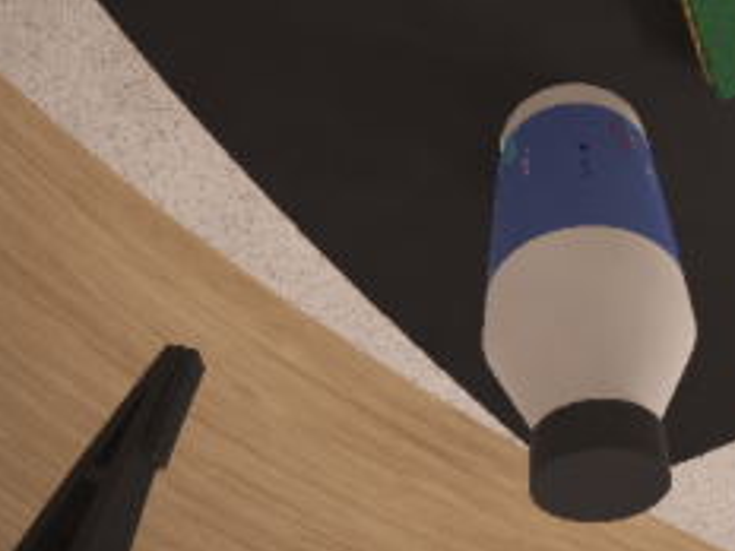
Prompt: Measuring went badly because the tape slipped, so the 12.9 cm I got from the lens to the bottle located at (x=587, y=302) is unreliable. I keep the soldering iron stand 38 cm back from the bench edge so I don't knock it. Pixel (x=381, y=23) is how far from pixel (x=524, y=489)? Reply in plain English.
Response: Estimated: 160.6 cm.

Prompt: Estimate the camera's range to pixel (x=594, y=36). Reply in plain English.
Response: Around 21.1 cm.

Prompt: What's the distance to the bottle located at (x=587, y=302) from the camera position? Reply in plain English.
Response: Its depth is about 14.7 cm.

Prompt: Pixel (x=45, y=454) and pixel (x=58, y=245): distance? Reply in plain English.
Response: I get 100.9 cm.

